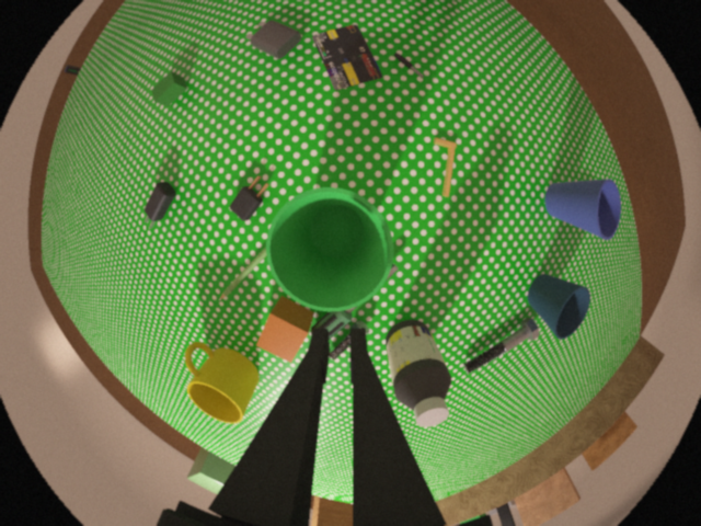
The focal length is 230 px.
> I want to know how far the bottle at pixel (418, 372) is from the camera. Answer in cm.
19
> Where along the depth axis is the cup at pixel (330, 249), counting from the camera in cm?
24.4
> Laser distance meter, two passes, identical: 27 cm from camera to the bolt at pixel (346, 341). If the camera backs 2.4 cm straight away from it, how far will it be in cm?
29.4
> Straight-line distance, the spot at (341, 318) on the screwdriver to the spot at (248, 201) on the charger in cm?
15.9
